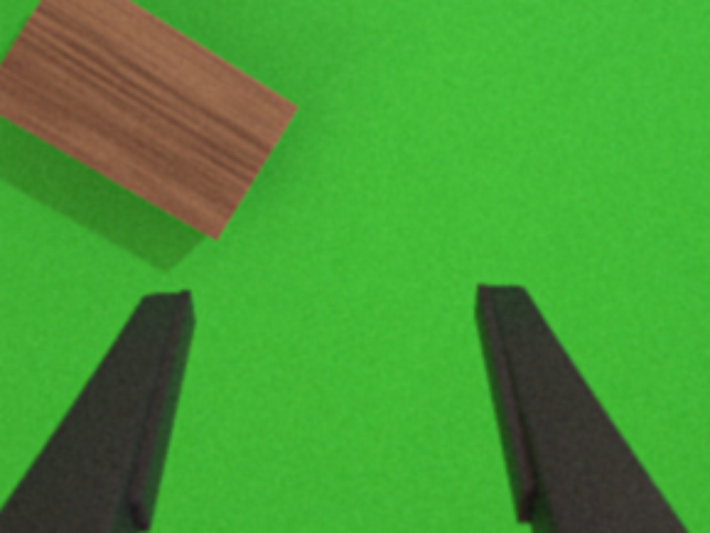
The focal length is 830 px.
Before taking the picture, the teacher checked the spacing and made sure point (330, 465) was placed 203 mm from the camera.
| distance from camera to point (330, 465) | 203 mm |
